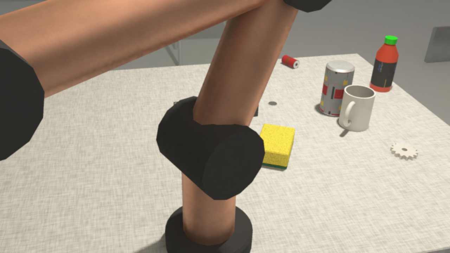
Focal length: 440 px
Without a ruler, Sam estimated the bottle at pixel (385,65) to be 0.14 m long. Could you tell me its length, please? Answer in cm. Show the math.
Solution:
Distance ≈ 115.5 cm
Edges: (378, 91), (392, 36)
Size in pixels = √((392 - 378)² + (91 - 36)²) = 57 px
Physical size = distance × size in pixels / focal length = 115.5 × 57 / 440 = 15.0 cm
